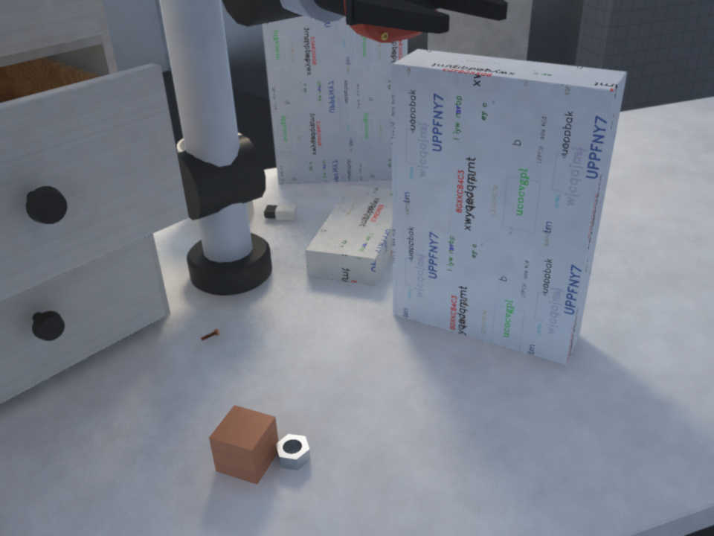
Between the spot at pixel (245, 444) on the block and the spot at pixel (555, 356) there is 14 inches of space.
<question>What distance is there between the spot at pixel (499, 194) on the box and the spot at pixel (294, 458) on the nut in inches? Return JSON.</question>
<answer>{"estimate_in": 12.9}</answer>
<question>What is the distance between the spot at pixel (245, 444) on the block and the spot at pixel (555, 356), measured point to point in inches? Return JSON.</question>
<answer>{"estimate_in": 14}</answer>
